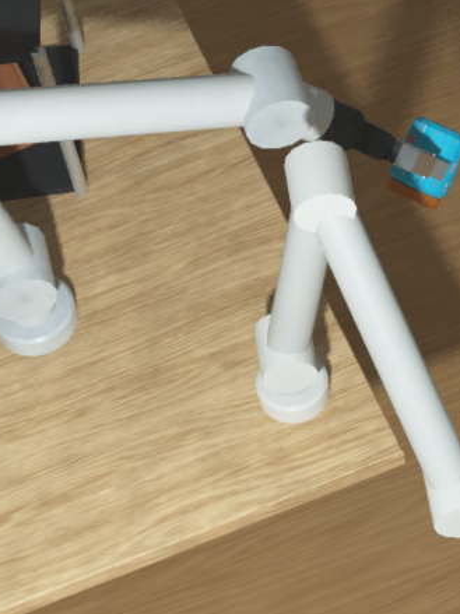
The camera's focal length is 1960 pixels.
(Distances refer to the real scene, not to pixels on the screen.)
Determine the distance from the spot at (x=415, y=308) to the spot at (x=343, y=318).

12 centimetres

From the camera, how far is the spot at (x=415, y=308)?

333 centimetres

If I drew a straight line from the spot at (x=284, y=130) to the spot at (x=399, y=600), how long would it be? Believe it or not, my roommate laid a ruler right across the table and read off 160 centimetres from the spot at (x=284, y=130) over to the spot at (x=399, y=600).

160 centimetres

